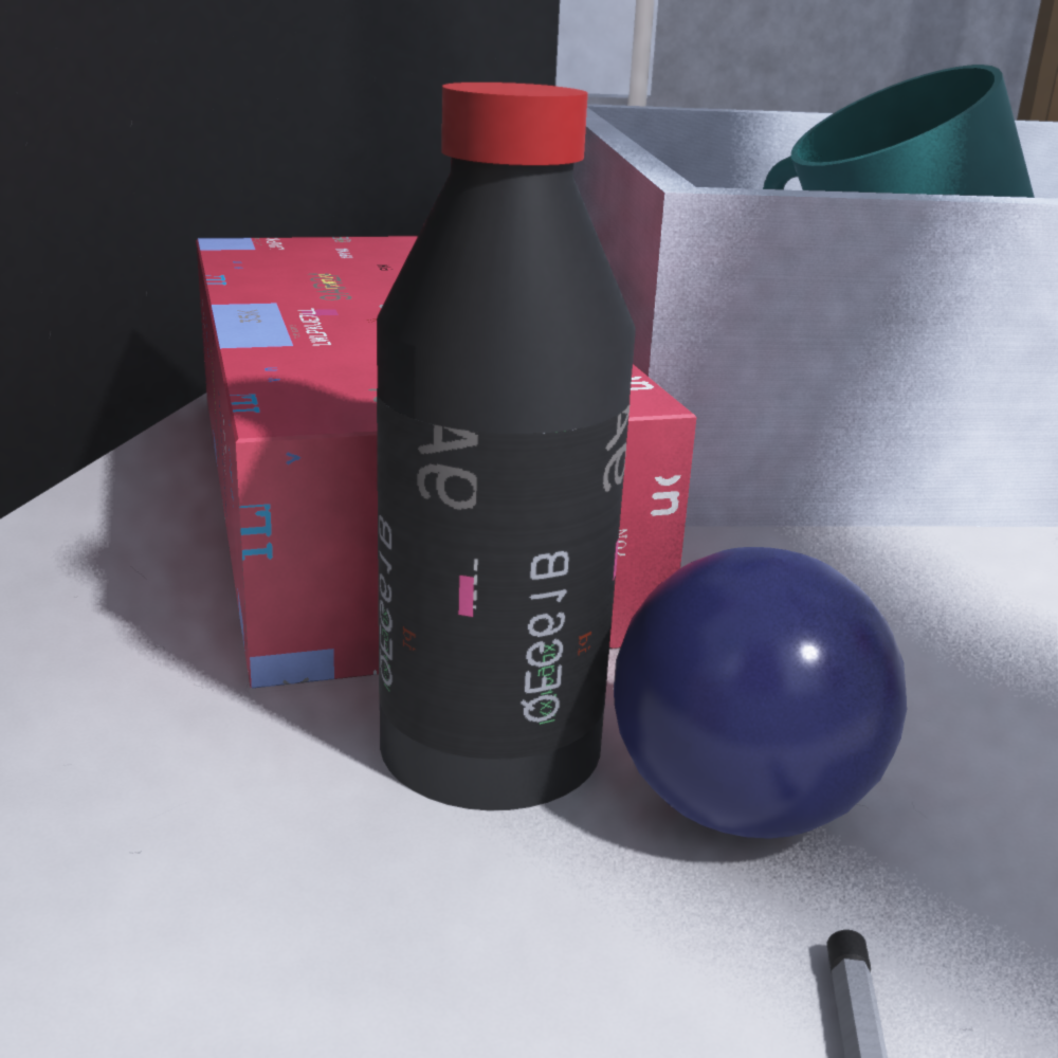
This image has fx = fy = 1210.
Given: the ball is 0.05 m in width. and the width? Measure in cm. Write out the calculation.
True size ≈ 5.0 cm (your figure)
No estimate is needed, so the answer is 5.0 cm.
